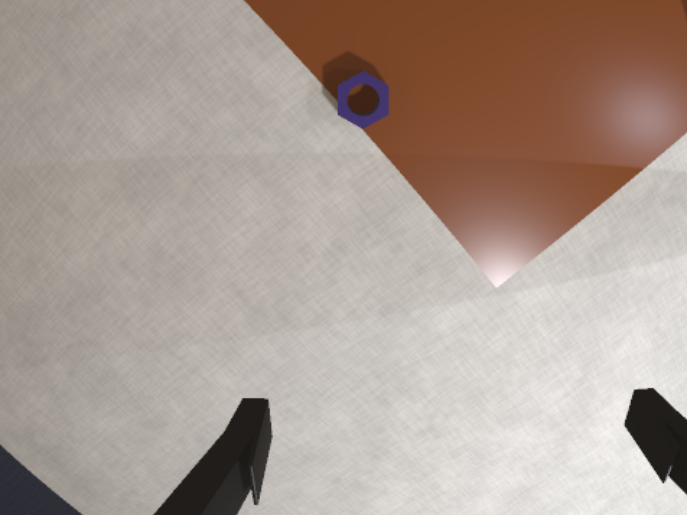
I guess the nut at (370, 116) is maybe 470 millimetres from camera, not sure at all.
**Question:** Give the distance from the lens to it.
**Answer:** 393 millimetres.

